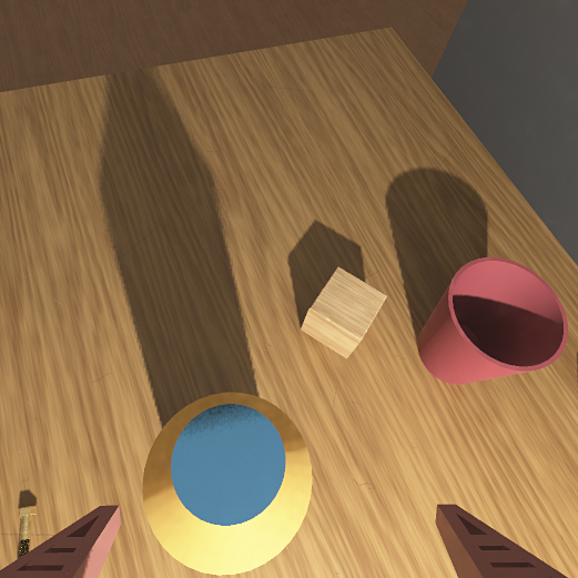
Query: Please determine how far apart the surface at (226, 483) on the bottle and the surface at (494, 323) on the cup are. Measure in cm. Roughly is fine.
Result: 31 cm.
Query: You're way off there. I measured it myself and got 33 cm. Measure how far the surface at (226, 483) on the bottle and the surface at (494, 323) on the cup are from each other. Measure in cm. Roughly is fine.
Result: 33 cm.
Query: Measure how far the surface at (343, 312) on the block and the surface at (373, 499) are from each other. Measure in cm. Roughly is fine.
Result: 15 cm.
